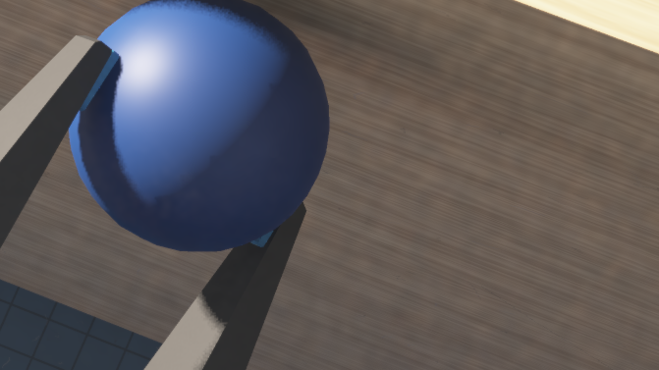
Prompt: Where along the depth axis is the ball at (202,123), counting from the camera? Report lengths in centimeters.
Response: approx. 42 centimeters

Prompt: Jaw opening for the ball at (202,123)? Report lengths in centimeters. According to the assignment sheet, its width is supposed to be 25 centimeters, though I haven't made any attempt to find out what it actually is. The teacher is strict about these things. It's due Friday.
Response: approx. 5 centimeters

